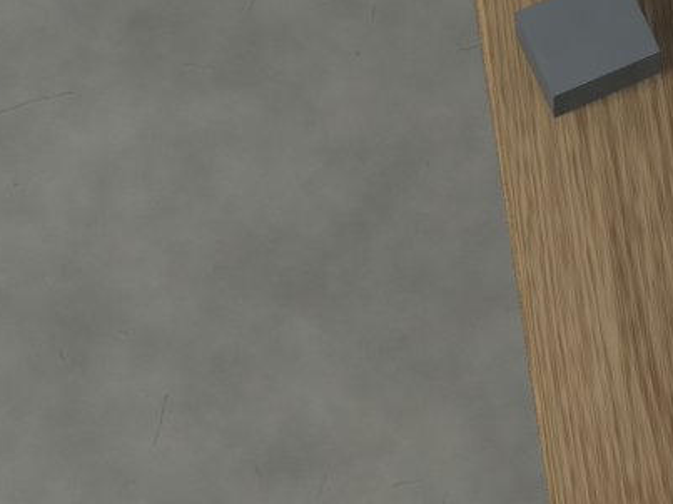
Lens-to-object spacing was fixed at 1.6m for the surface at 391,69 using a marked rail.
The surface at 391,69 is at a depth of 1.6m.
